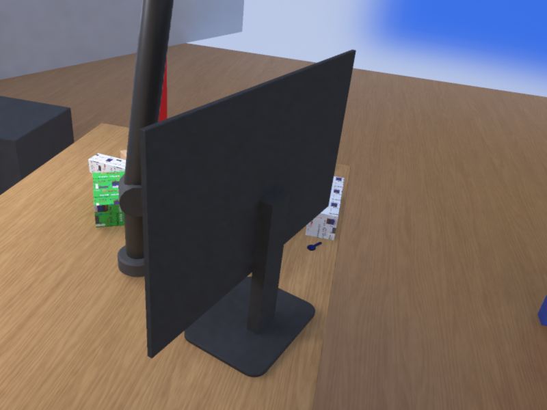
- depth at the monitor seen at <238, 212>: 75.4 cm
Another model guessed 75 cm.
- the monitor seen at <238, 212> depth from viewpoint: 75.4 cm
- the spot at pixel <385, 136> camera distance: 399.4 cm
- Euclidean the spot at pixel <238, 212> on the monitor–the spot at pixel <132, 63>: 464.5 cm
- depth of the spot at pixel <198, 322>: 93.5 cm
